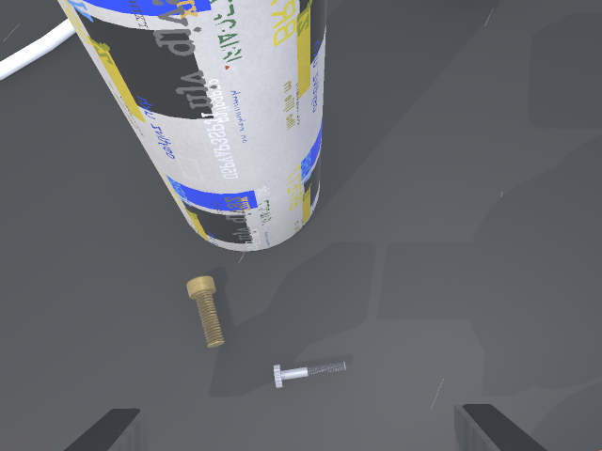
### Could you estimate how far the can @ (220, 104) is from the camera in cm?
10.1 cm

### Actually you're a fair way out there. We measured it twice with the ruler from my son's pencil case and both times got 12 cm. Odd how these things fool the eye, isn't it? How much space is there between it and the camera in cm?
12 cm

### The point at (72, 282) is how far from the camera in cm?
21.9 cm

